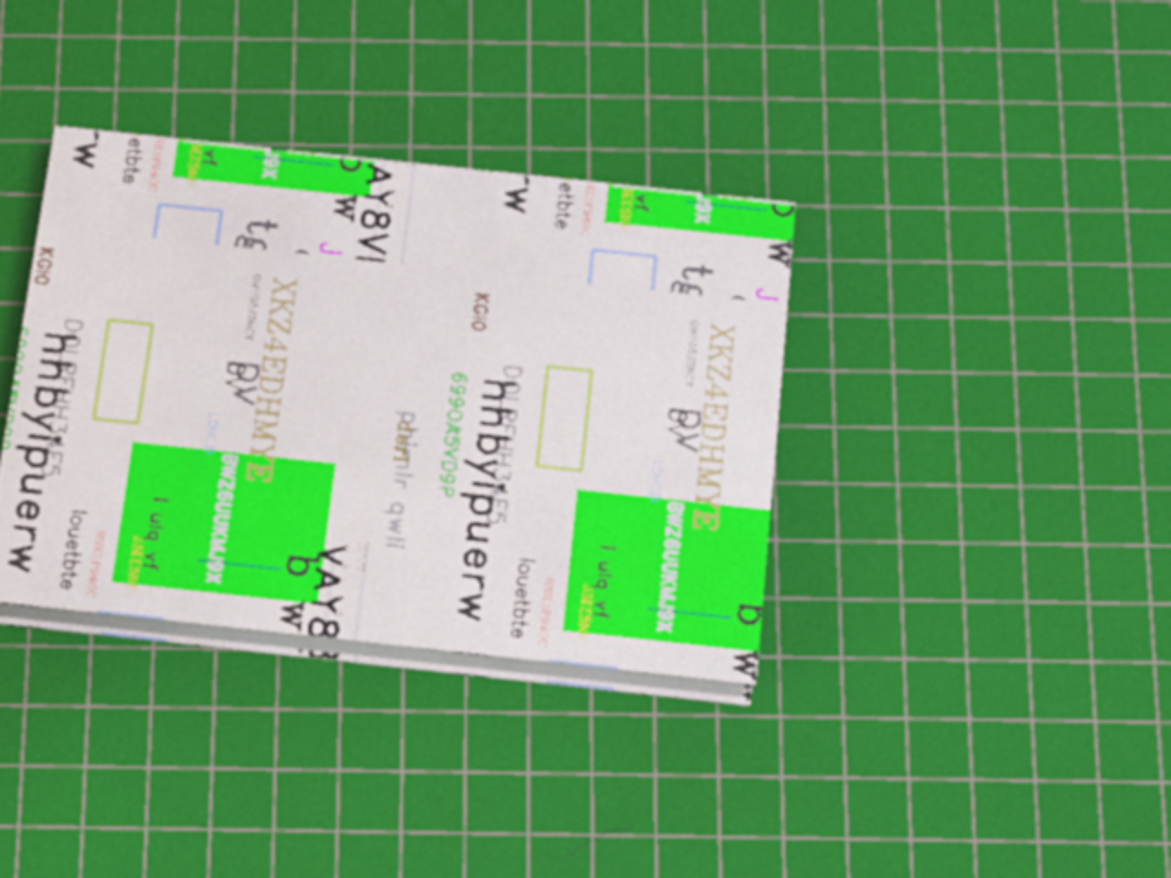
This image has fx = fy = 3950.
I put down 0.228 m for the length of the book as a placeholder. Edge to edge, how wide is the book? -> about 0.131 m
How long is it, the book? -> about 0.19 m
